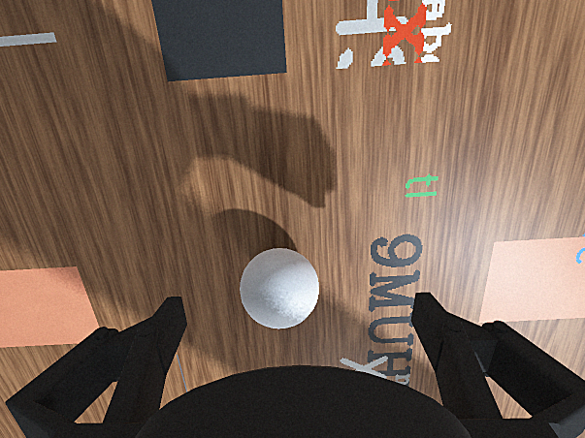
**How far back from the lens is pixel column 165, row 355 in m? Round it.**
0.11 metres.

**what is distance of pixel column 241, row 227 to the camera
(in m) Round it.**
0.18 metres.

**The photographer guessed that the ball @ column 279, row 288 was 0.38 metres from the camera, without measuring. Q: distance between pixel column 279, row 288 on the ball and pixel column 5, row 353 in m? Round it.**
0.2 metres.

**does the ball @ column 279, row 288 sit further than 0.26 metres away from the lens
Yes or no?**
No.

